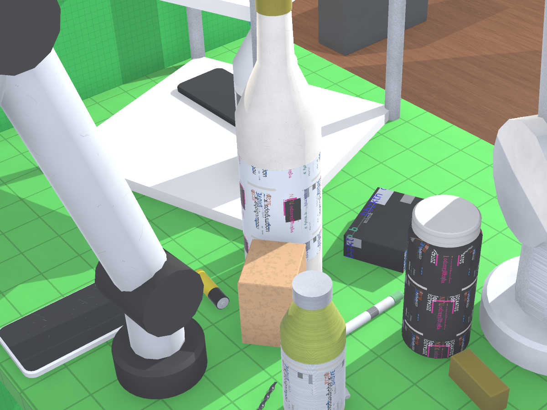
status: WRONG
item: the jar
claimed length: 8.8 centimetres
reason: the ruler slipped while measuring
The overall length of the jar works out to 14.8 centimetres.
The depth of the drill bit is 77.8 centimetres.
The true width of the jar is 6 centimetres.
